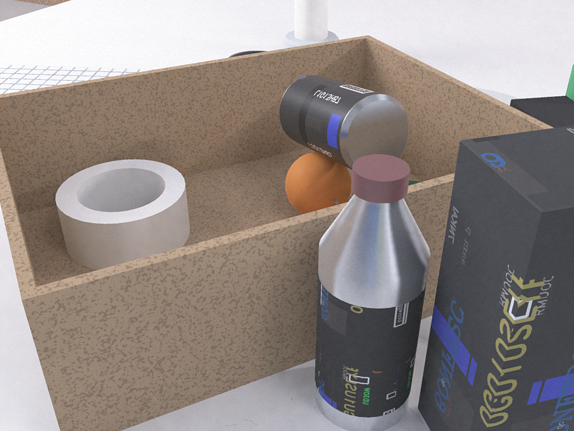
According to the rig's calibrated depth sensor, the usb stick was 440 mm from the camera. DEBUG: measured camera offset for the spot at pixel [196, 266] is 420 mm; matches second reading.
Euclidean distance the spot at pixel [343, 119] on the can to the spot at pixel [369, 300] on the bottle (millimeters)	224
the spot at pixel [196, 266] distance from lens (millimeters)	420
